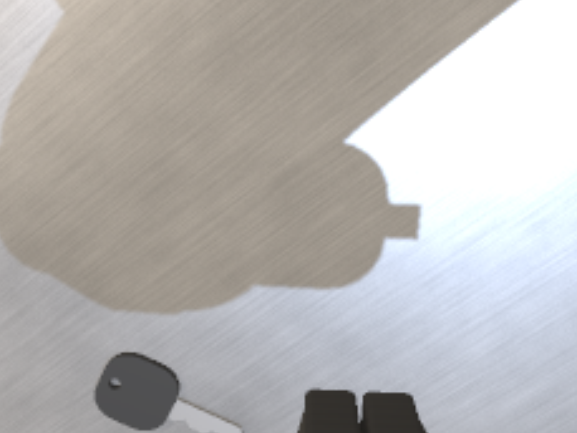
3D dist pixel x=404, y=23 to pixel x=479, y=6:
2.1 cm
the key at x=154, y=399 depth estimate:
24.9 cm
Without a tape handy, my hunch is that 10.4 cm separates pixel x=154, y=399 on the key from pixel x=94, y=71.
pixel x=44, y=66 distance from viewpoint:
22.4 cm
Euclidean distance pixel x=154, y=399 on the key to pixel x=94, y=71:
10.5 cm
